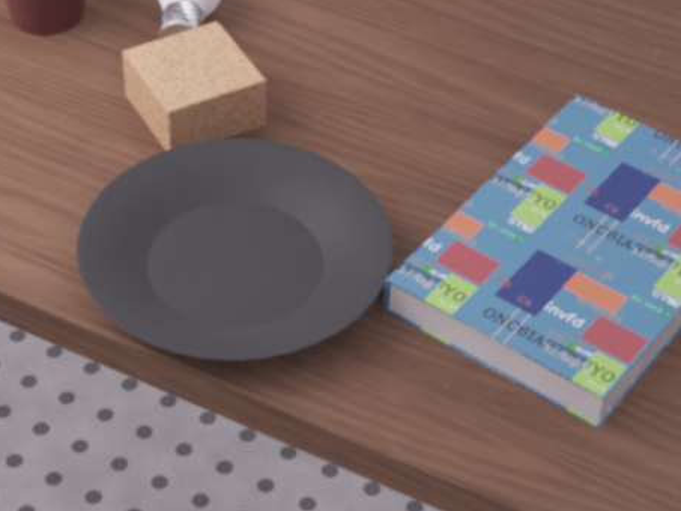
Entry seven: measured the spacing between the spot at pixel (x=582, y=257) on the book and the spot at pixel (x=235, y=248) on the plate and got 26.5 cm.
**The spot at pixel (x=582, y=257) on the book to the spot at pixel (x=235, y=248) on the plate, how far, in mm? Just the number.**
265

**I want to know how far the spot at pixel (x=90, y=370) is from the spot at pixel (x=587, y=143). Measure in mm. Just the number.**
1322

